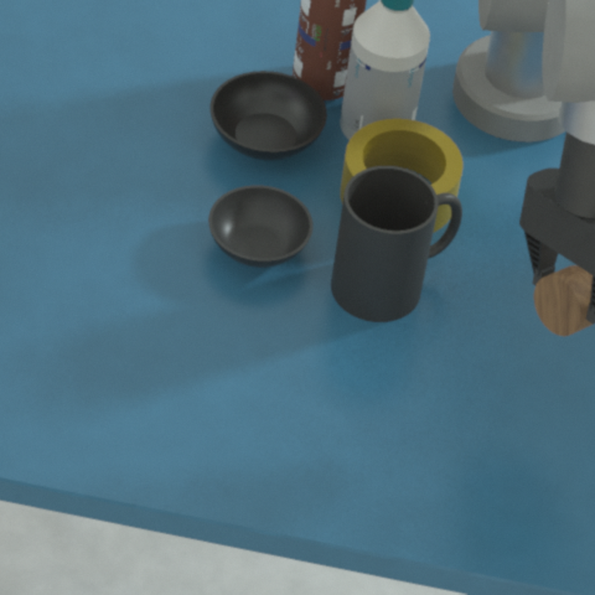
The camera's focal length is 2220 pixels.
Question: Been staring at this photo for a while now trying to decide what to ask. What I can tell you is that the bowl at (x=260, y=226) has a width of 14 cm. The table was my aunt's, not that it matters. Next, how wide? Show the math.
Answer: Actual span ≈ 14.0 cm, as given
No estimate is needed, so the answer is 14.0 cm.
